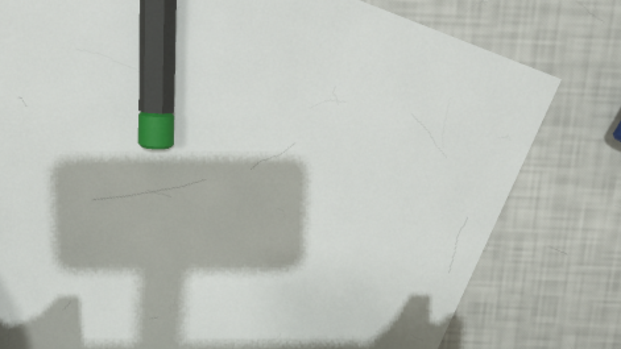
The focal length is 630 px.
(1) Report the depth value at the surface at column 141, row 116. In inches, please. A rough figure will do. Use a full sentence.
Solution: Measured from the camera, the surface at column 141, row 116 is 7 inches away.
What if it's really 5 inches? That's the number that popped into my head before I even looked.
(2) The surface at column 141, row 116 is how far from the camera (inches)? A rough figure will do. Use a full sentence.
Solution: The camera sees the surface at column 141, row 116 at a depth of 7 inches.
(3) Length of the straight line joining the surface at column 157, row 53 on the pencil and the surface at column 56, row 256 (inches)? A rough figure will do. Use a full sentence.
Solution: As the crow flies, the surface at column 157, row 53 on the pencil to the surface at column 56, row 256 is 3 inches.
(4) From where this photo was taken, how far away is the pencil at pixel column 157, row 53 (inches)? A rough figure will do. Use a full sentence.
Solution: The range from the camera to the pencil at pixel column 157, row 53 is 7 inches.
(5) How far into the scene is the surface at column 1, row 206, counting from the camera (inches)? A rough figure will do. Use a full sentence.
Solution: The distance from the camera to the surface at column 1, row 206 is 8 inches.
